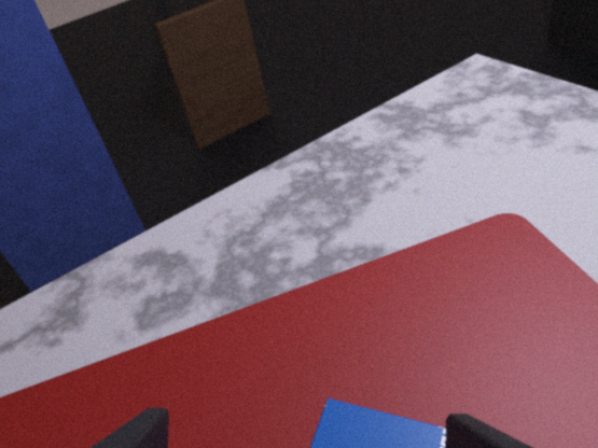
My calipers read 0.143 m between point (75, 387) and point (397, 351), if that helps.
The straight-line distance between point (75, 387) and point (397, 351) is 0.143 m.
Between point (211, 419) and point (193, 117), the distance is 1.503 m.
